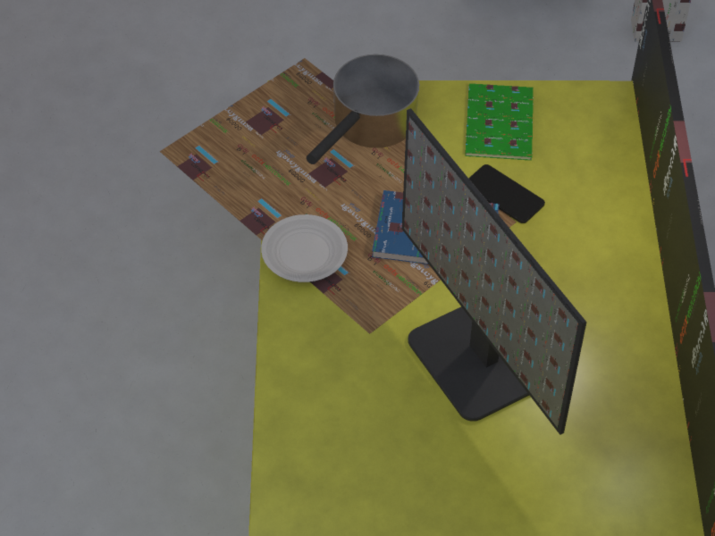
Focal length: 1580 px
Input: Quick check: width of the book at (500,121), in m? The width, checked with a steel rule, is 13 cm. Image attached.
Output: 0.13m.
